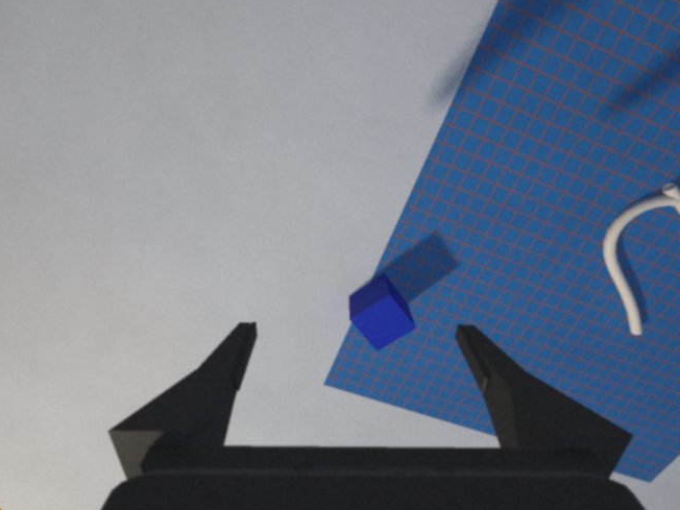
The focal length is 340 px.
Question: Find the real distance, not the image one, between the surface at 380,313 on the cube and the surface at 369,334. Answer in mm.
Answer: 16

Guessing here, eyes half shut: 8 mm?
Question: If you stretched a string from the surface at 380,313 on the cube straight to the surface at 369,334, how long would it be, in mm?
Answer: 16

